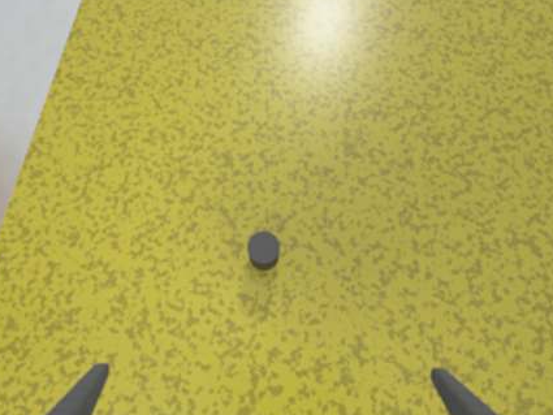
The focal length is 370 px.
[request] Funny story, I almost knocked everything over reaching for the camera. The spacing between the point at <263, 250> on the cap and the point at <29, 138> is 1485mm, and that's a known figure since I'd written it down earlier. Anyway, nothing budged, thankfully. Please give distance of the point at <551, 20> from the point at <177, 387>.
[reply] The vector from the point at <551, 20> to the point at <177, 387> has a length of 390mm.
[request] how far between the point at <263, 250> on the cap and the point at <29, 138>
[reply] The straight-line distance between the point at <263, 250> on the cap and the point at <29, 138> is 1485mm.
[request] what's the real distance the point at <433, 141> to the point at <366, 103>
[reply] Between the point at <433, 141> and the point at <366, 103>, the distance is 55mm.
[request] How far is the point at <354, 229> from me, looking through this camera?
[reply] The camera is separated from the point at <354, 229> by 244mm.
